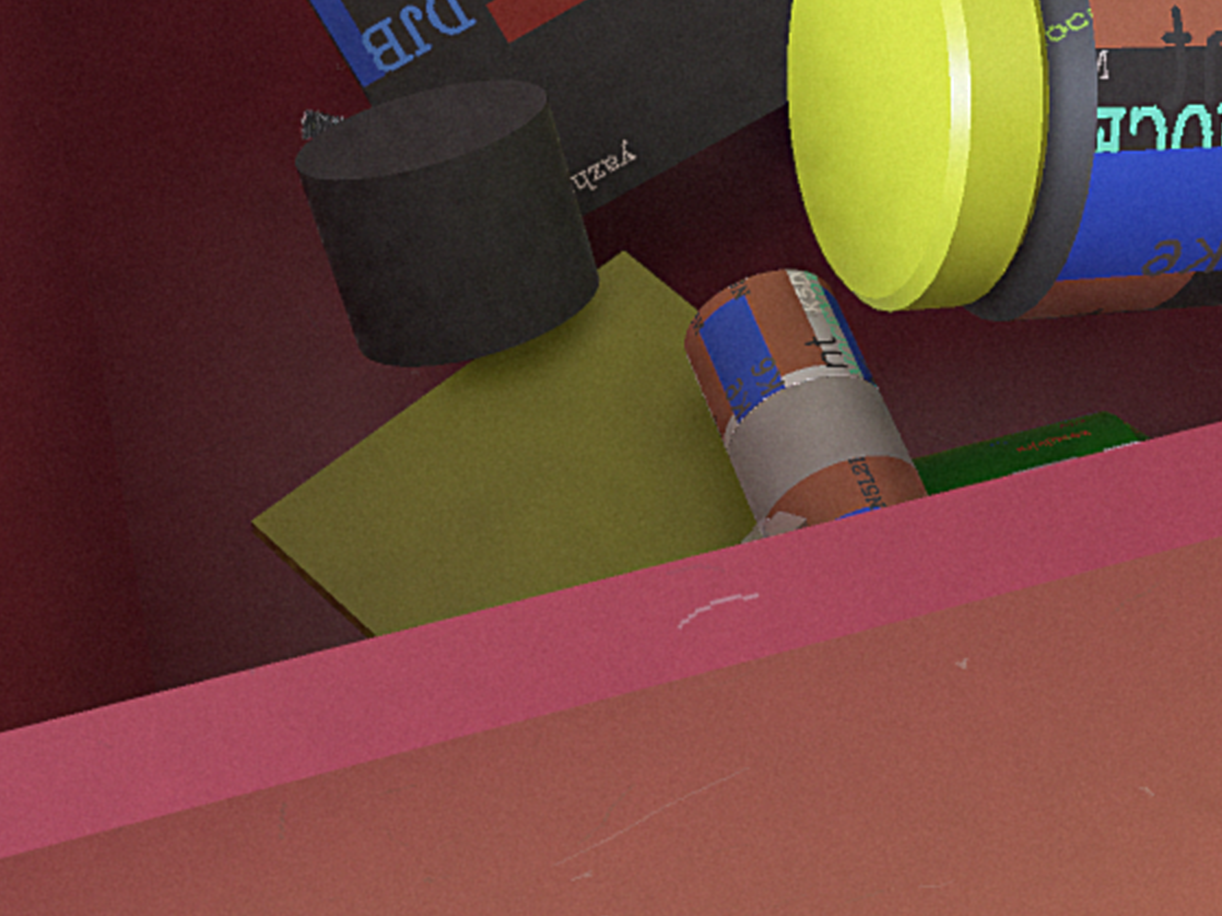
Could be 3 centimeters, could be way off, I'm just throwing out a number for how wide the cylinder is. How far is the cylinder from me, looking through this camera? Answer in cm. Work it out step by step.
Physical span ≈ 4.1 cm
Opposite edges: (330, 264), (571, 184)
Span in pixels = √((571 - 330)² + (264 - 184)²) = 254 px
Focal length ≈ 2380 px
Distance from the camera = focal length × physical span / span in pixels = 2380 × 4.1 / 254 = 38.4 cm
